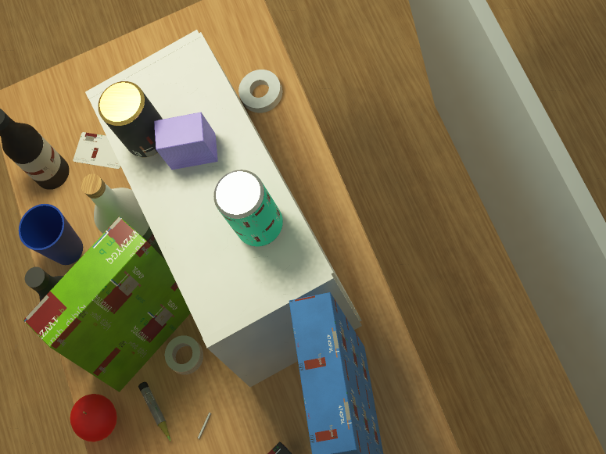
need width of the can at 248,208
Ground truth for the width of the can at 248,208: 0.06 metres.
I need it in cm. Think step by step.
Physical size ≈ 6.0 cm (given)
There's nothing to calculate: the width is 6.0 cm.
